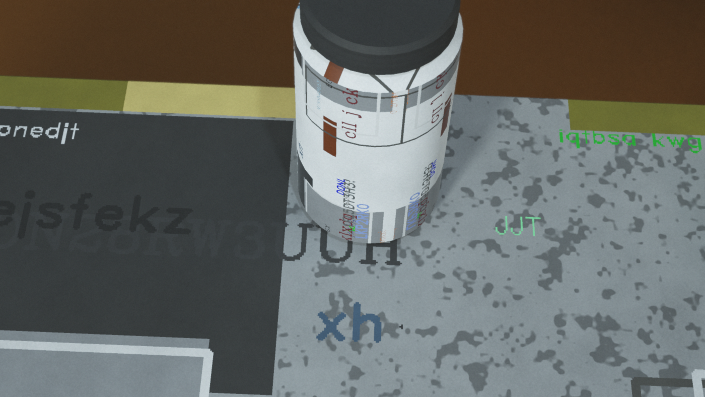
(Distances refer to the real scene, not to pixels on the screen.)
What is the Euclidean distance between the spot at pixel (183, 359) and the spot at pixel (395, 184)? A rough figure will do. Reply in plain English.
11 centimeters

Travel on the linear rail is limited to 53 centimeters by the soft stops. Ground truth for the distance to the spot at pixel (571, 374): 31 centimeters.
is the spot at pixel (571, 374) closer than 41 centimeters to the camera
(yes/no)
Yes

